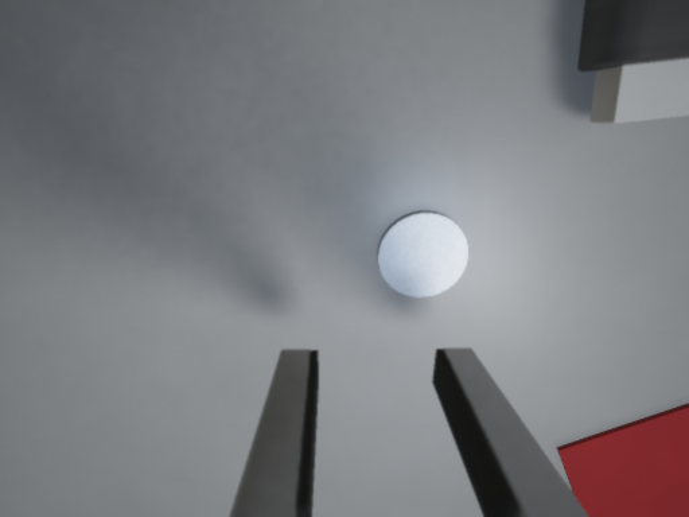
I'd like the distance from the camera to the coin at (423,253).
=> roughly 0.092 meters
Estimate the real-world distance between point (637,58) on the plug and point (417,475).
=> roughly 0.125 meters
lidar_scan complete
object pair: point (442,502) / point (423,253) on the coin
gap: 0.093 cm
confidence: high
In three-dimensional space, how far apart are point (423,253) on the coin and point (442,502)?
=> Roughly 0.093 meters. The 0.093 cm figure must have the wrong number or unit.
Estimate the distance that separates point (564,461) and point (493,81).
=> roughly 0.117 meters
